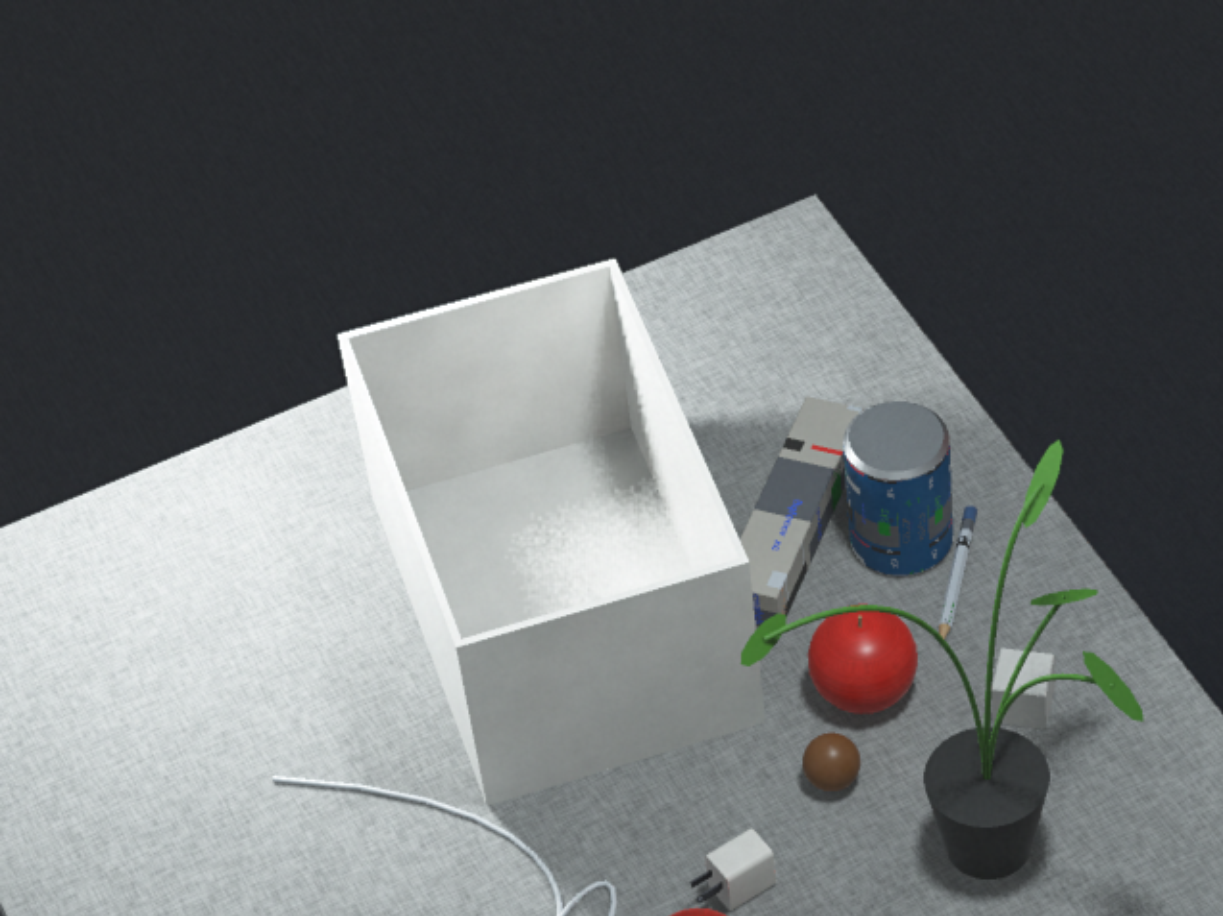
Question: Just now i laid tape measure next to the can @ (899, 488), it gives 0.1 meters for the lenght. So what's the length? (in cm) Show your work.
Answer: True size ≈ 10.0 cm (from the question)
No estimate is needed, so the answer is 10.0 cm.
